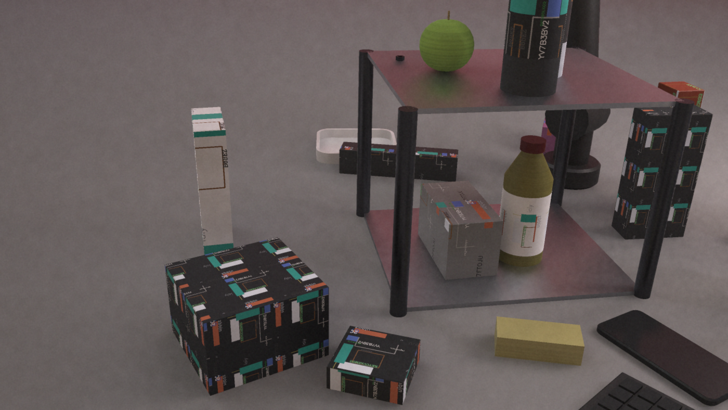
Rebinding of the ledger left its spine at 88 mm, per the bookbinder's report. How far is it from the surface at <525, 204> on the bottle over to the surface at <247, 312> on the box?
377 mm

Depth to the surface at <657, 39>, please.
2225 mm

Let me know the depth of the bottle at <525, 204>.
838 mm

